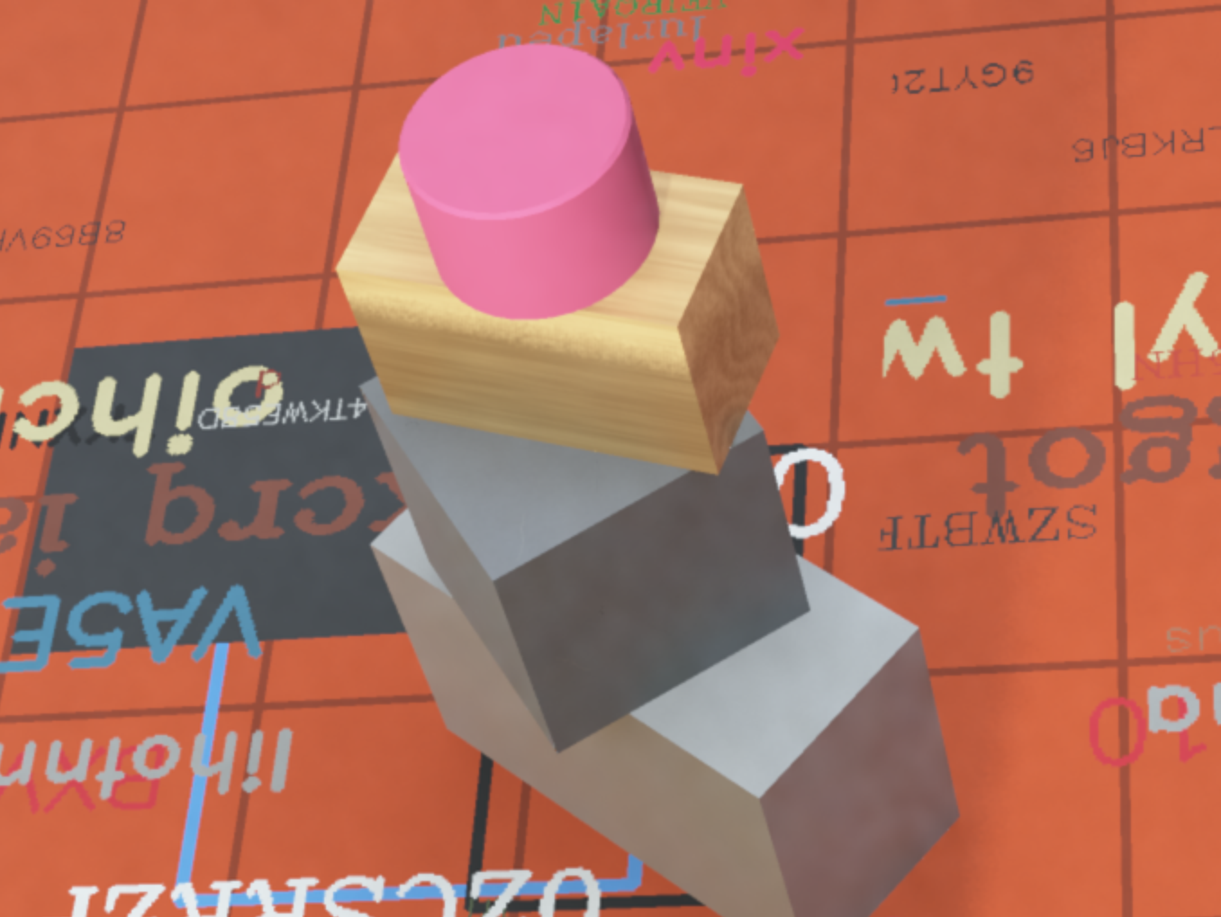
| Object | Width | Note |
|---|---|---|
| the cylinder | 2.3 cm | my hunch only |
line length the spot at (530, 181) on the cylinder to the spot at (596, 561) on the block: 6.5 cm
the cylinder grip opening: 3.2 cm
